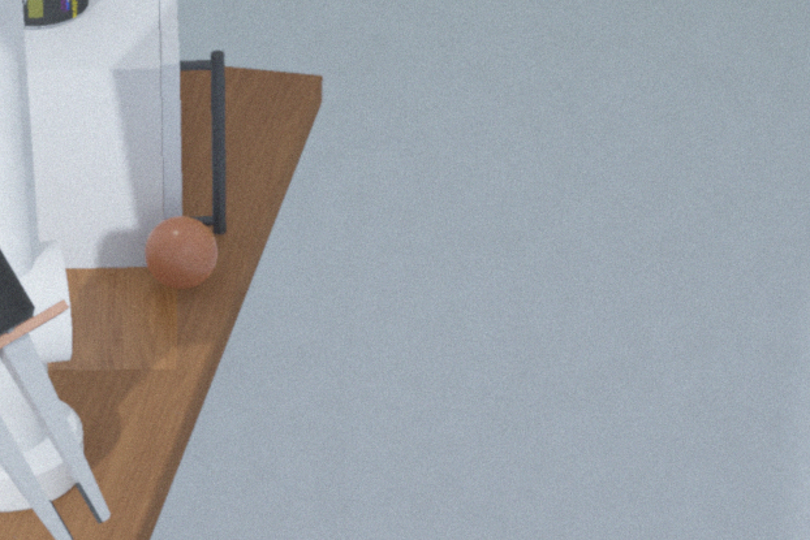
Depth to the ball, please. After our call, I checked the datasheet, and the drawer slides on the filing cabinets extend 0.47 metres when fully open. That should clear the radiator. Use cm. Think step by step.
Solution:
Physical size ≈ 5.5 cm
Edge pixels: (145, 252), (216, 252)
Size in pixels = 216 - 145 = 71 px
Focal length ≈ 2880 px
Depth = focal length × physical size / size in pixels = 2880 × 5.5 / 71 = 223.1 cm
